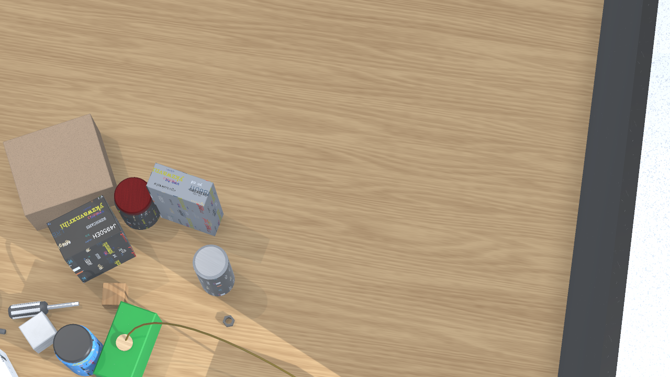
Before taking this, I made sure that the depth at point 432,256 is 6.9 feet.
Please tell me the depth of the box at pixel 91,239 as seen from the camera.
6.5 feet from the camera.
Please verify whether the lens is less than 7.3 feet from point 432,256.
Yep.
